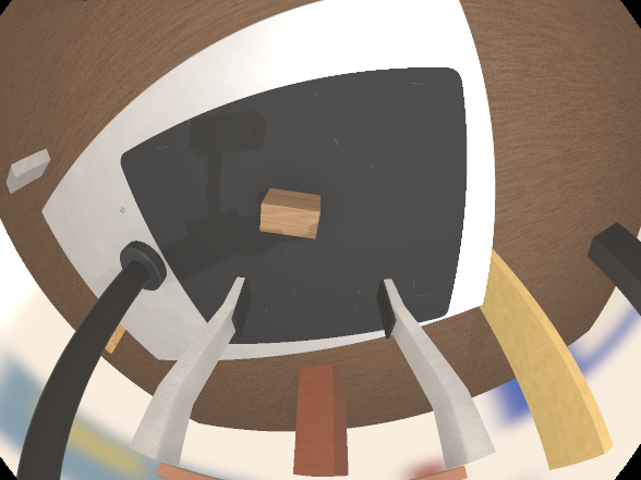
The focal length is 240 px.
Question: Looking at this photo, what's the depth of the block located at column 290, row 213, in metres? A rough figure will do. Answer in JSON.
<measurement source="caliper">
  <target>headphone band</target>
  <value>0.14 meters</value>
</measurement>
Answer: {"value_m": 0.23}

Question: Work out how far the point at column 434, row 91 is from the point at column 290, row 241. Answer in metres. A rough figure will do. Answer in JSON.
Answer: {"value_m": 0.25}

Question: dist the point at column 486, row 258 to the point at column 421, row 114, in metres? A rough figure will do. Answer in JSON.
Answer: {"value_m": 0.25}

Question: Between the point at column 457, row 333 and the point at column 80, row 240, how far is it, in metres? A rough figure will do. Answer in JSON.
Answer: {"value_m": 2.4}

